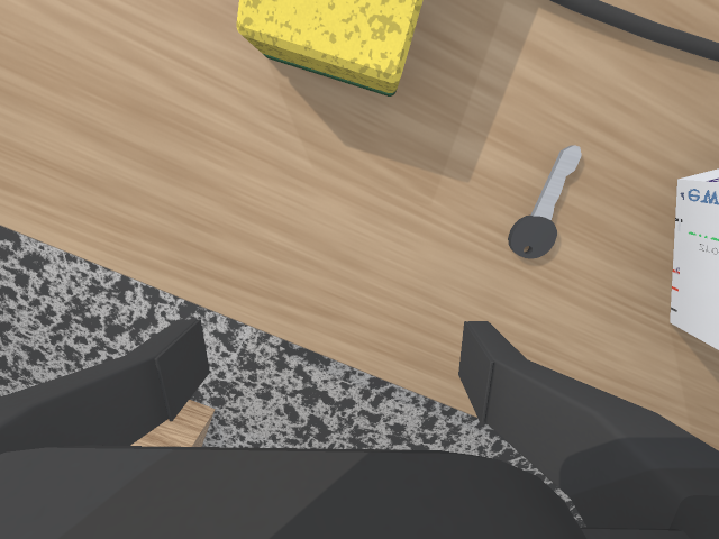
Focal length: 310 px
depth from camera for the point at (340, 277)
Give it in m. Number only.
0.157
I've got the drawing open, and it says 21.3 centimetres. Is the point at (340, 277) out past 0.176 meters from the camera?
Yes
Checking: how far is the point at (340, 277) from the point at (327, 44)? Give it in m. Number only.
0.13
